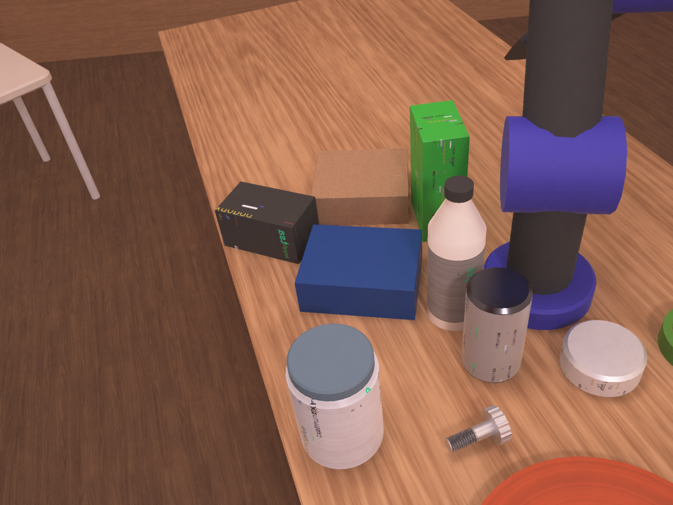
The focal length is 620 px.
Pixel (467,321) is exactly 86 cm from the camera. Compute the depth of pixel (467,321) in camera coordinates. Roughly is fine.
No need to estimate: it's 86 cm.
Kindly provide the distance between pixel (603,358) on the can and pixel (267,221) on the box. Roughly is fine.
Straight line: 58 cm.
